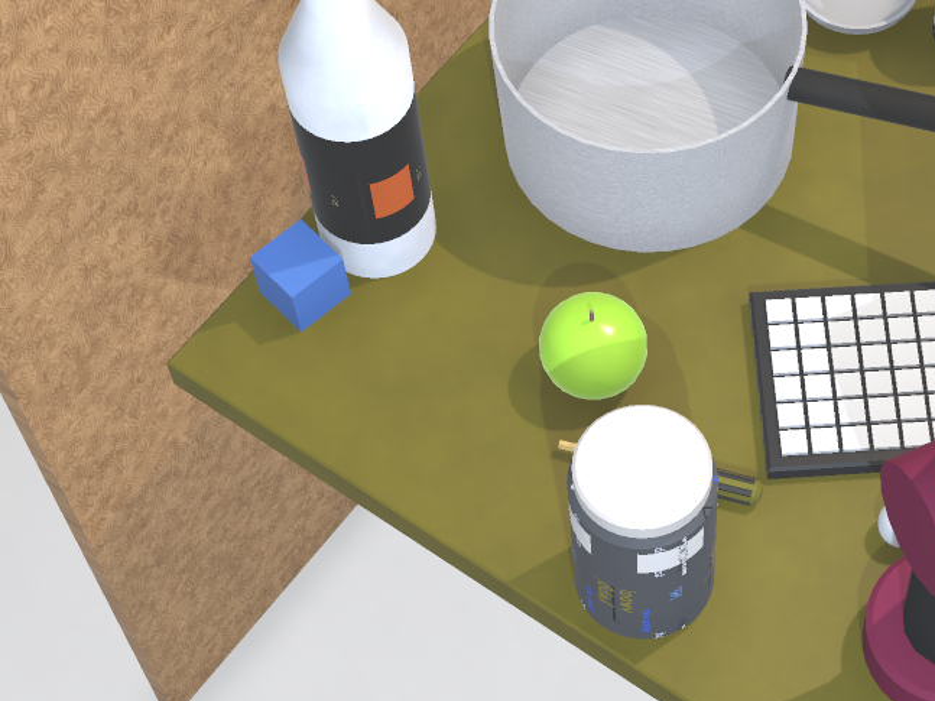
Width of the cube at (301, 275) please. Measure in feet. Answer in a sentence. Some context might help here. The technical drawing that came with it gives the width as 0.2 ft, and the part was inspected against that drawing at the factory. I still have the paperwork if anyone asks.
In reality, the cube at (301, 275) is 0.2 ft wide.
